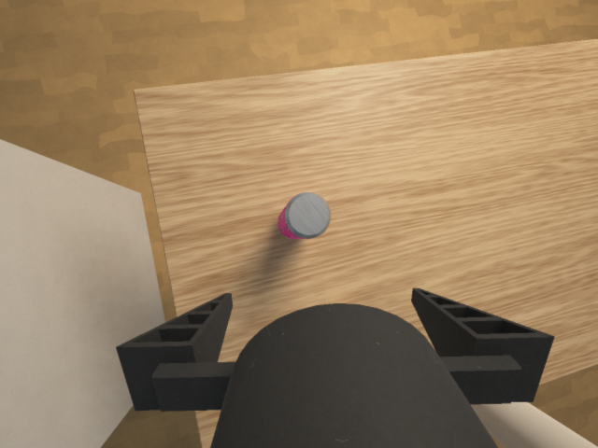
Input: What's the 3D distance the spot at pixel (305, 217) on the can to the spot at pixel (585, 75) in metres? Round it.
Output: Looks like 0.69m.
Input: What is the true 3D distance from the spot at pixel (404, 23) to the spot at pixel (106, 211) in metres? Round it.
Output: The distance is about 1.49m.
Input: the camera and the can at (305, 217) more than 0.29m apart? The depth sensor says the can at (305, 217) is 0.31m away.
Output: yes
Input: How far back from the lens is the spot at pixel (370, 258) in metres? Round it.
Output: Depth: 0.47m.
